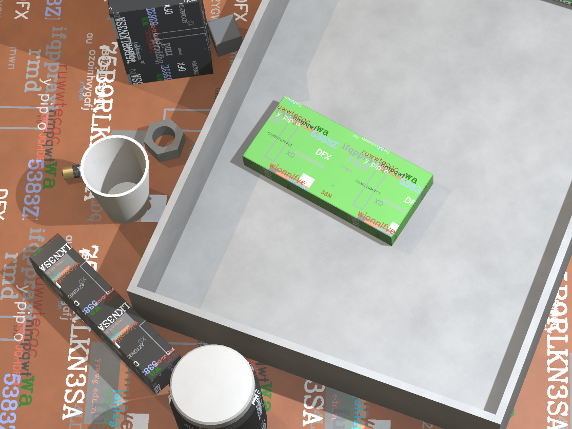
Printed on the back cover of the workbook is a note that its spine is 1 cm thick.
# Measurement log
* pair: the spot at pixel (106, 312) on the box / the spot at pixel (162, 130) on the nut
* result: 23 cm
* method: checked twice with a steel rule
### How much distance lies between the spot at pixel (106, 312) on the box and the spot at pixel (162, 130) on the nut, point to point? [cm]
23 cm

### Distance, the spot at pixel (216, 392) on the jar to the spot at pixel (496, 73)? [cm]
51 cm

